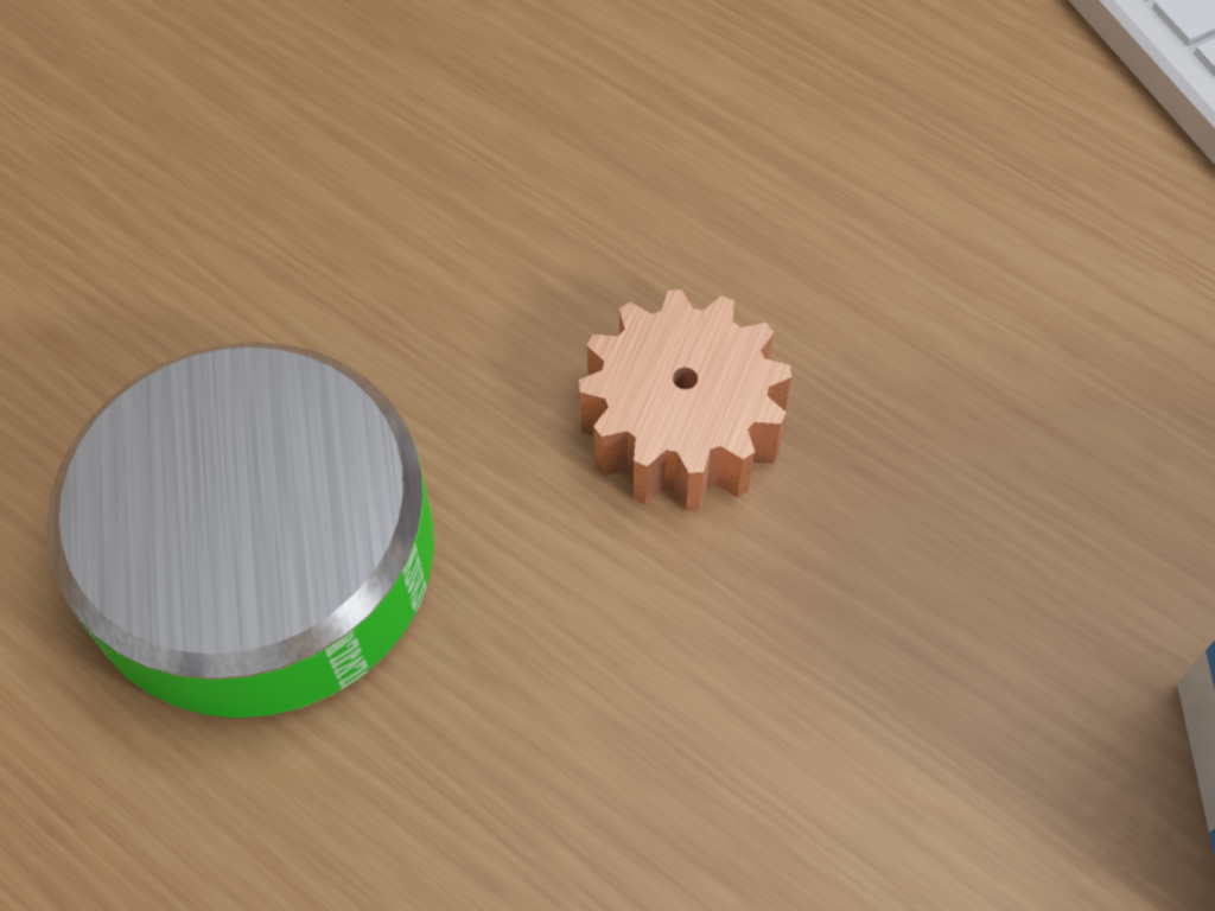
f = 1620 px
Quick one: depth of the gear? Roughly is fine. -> 15 inches.
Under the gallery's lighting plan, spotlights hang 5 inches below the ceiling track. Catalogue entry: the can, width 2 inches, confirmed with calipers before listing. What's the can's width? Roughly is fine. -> 2 inches.
